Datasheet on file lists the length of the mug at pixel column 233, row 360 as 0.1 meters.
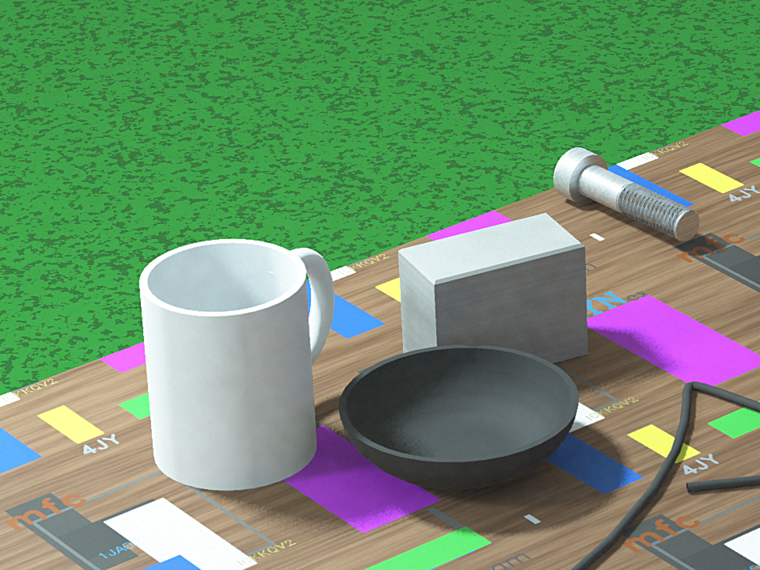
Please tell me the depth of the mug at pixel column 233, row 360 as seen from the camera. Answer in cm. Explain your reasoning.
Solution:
True span ≈ 10.0 cm (as stated)
Edges: (232, 239), (253, 488)
Span in pixels = √((253 - 232)² + (488 - 239)²) = 250 px
Focal length ≈ 4060 px
Distance from the camera = focal length × true span / span in pixels = 4060 × 10.0 / 250 = 162.4 cm
